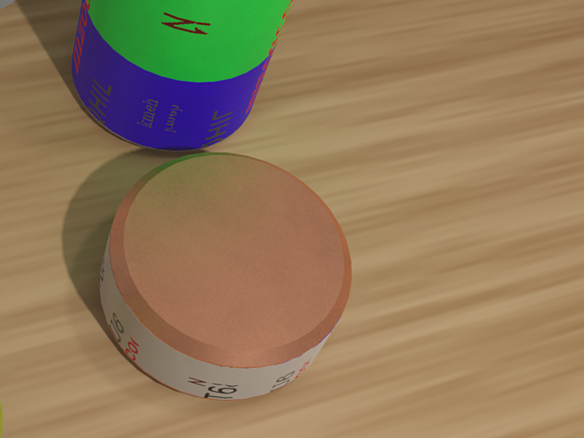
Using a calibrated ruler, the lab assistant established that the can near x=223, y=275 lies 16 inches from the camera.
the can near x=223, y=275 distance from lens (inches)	16
